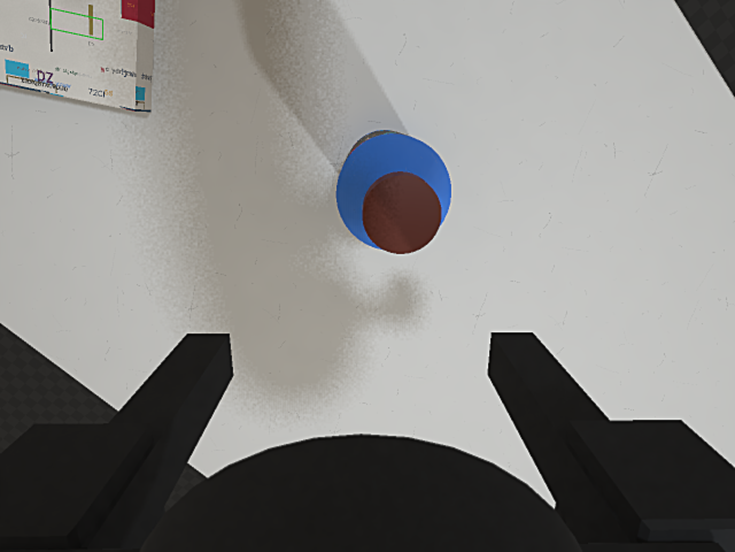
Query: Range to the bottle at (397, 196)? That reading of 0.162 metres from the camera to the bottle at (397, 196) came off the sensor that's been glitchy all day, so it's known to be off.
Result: 0.166 metres
